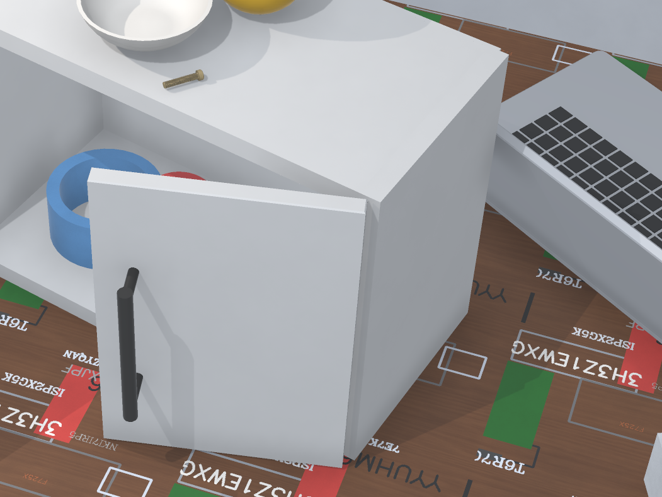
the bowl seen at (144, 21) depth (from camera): 127.1 cm
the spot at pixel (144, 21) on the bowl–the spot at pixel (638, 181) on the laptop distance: 52.2 cm
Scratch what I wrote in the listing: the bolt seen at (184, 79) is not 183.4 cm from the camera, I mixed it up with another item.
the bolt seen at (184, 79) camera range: 122.7 cm
